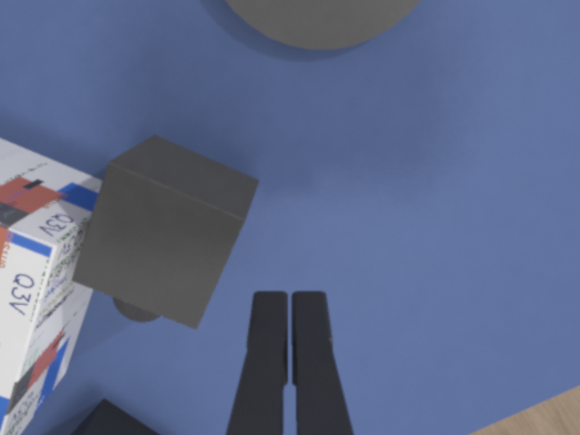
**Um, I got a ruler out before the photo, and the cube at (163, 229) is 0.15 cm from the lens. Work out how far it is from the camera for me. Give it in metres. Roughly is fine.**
Roughly 0.15 metres. The 0.15 cm figure must have the wrong number or unit.

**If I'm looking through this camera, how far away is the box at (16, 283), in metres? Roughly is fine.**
0.15 metres.

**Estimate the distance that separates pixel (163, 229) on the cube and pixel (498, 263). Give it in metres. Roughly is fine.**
0.14 metres.

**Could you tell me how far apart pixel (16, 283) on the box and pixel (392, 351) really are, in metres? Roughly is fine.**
0.16 metres.

